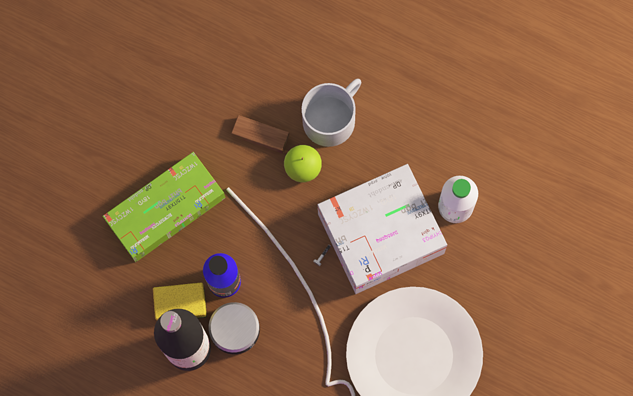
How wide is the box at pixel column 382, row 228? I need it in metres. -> roughly 0.17 metres
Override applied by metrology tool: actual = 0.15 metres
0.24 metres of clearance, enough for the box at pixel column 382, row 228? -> Yes
